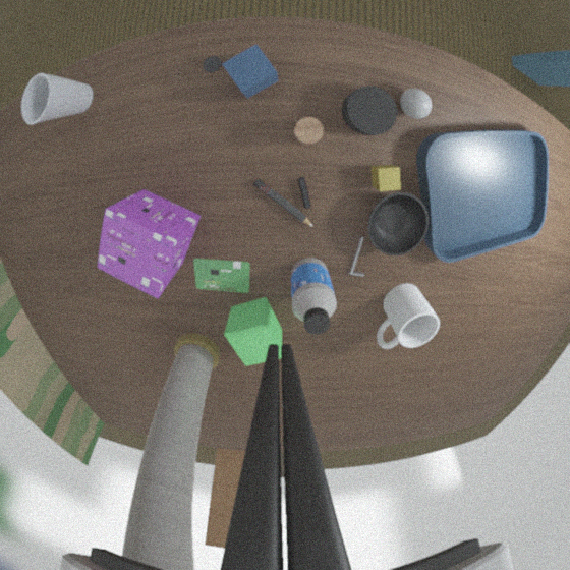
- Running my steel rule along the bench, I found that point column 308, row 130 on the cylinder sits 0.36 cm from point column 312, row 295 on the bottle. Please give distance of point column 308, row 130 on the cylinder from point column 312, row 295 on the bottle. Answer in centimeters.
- 0.36 cm can't be right. It looks like about 18.5 cm.
